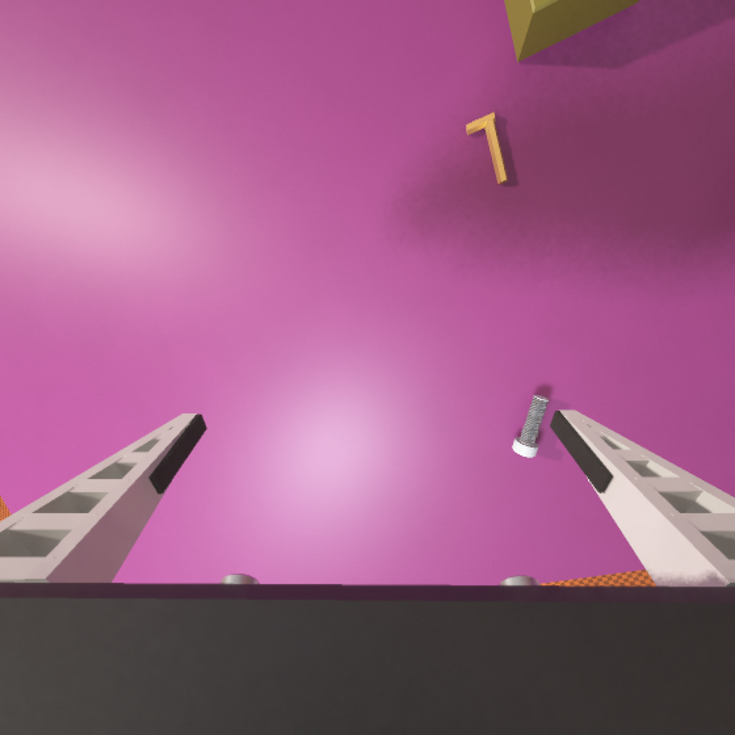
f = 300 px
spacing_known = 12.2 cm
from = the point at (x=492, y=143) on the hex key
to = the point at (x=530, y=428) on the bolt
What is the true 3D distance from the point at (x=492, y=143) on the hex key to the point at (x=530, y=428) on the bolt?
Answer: 12.2 cm
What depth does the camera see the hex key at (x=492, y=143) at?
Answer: ~12.4 cm
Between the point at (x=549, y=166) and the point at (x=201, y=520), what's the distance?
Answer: ~27.8 cm
